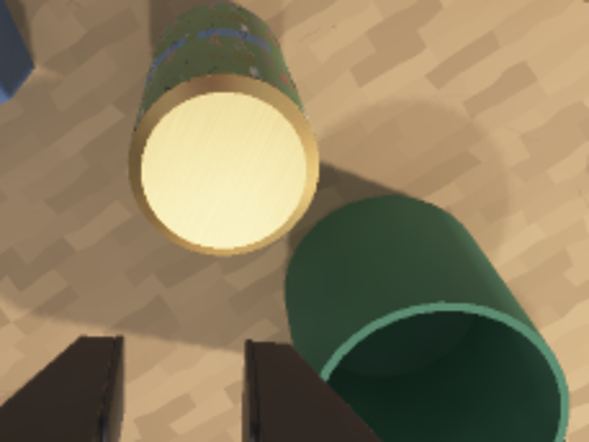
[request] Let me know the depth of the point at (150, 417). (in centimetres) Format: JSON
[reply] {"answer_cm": 43.6}
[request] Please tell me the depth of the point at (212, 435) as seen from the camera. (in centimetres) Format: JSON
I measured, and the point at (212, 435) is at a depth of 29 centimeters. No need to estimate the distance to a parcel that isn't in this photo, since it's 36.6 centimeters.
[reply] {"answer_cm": 29}
